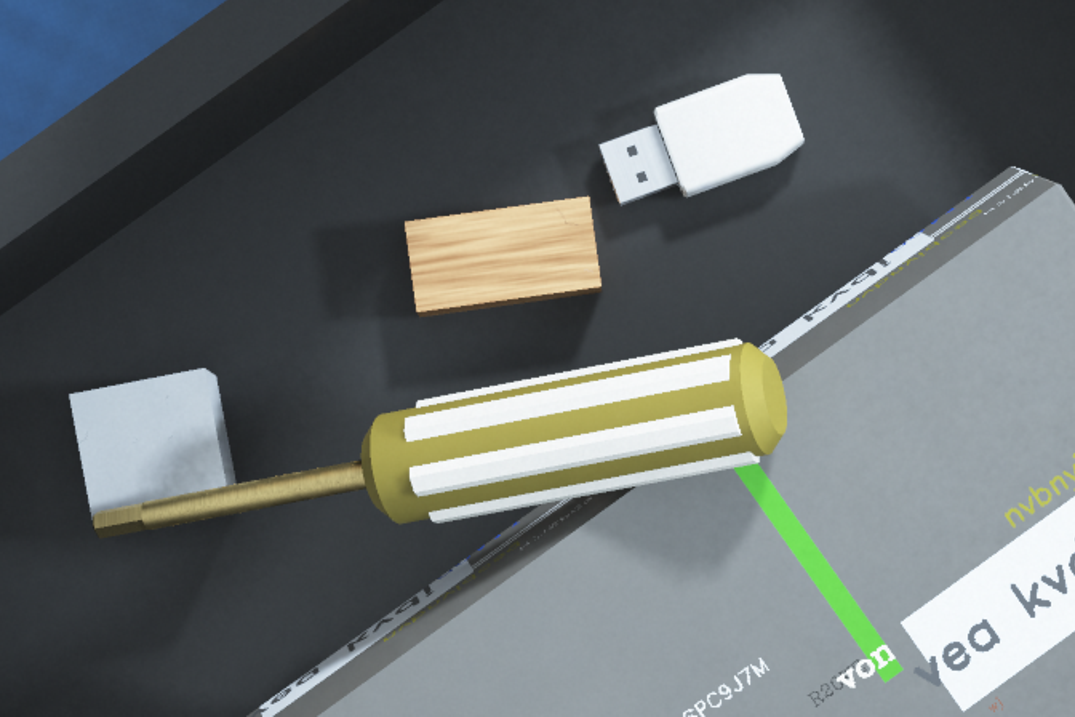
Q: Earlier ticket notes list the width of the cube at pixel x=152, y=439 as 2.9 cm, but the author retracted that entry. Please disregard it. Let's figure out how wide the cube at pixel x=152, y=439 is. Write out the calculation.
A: Depth ≈ 89.0 cm
Edges: (81, 455), (224, 427)
Apparent span = √((224 - 81)² + (455 - 427)²) = 146 px
Focal length ≈ 4830 px
Real span = depth · apparent span / focal length = 89.0 · 146 / 4830 = 2.7 cm
